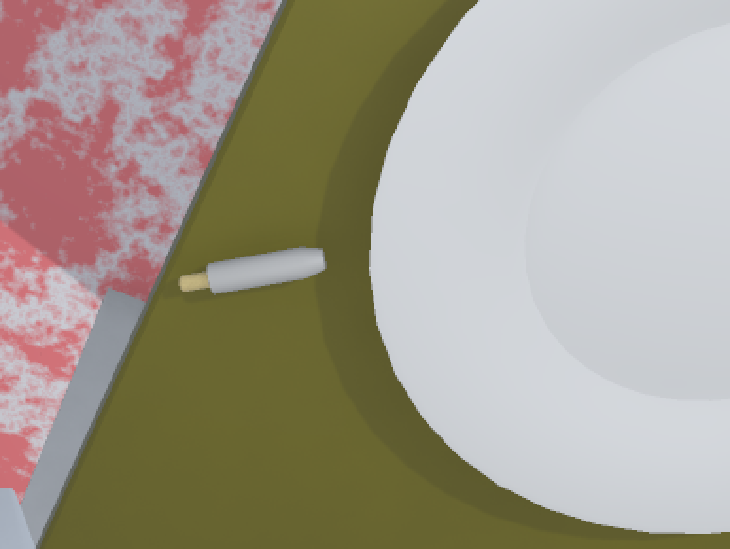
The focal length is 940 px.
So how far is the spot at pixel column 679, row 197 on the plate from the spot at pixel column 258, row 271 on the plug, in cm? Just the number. 13.9
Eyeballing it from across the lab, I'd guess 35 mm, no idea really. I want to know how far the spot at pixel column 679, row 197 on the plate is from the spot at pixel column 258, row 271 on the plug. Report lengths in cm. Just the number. 13.9
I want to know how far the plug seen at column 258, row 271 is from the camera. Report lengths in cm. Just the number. 31.1
